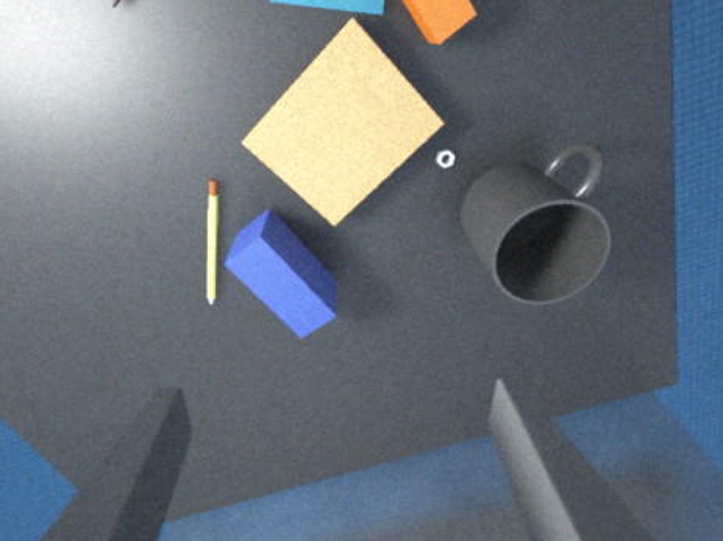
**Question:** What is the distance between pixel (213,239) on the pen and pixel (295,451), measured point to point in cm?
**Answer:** 30.6

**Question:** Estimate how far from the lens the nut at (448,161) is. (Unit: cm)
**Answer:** 38.1

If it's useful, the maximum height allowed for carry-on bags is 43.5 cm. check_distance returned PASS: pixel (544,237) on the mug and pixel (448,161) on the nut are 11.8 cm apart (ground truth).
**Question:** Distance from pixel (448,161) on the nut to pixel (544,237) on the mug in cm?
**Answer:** 11.8

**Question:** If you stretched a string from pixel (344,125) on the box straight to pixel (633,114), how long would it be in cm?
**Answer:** 24.5

